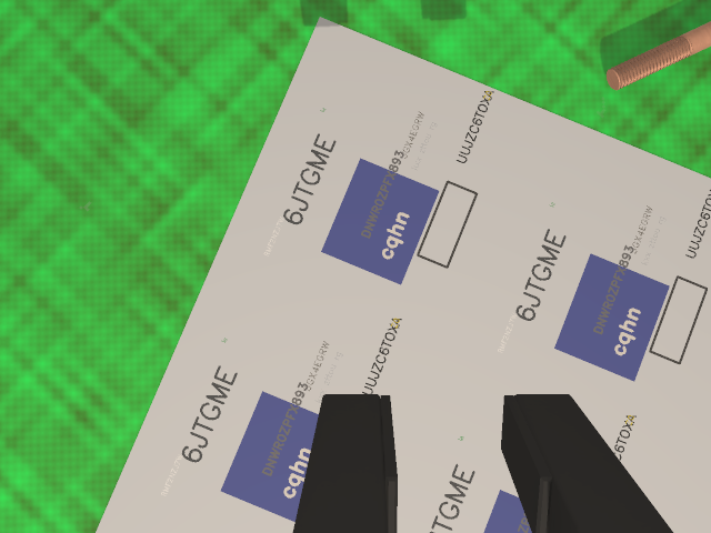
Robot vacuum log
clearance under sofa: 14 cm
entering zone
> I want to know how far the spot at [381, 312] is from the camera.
About 17 cm.
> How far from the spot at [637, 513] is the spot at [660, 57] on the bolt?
About 13 cm.
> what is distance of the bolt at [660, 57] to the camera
About 17 cm.
